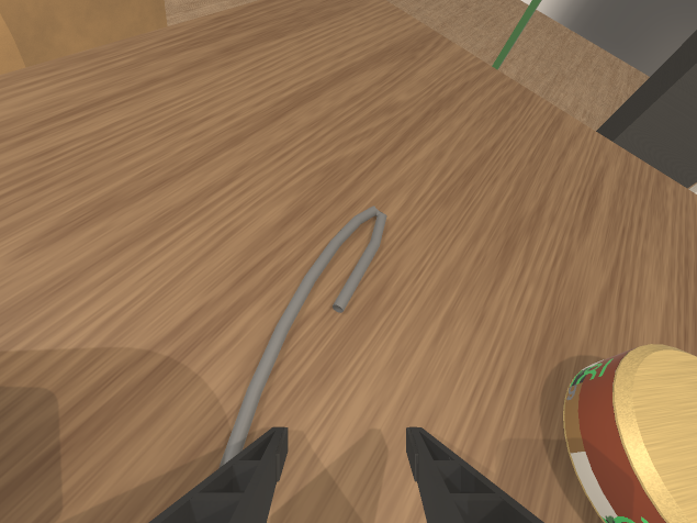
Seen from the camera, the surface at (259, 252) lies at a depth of 17 cm.
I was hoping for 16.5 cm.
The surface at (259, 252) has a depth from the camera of 17 cm.
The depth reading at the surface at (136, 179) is 17.3 cm.
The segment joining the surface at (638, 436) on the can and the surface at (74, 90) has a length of 29.5 cm.
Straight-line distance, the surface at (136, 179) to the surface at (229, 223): 4.8 cm.
